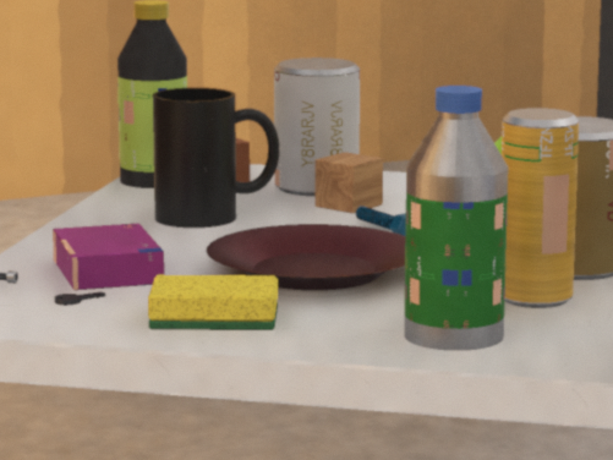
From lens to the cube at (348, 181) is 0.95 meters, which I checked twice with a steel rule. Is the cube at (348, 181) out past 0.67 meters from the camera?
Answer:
Yes
